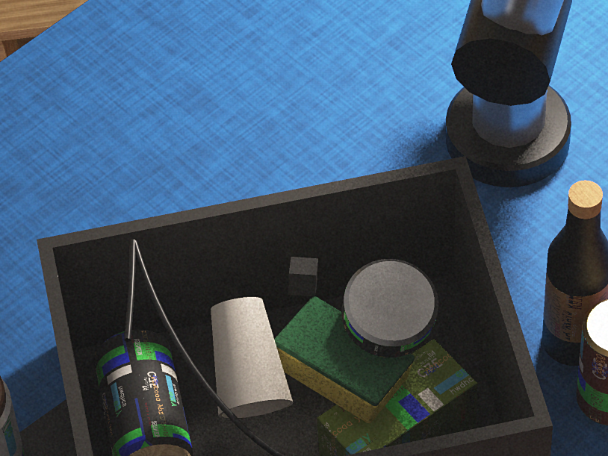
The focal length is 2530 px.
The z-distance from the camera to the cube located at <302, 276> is 7 feet.
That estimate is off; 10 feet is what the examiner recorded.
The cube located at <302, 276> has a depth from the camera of 10 feet.
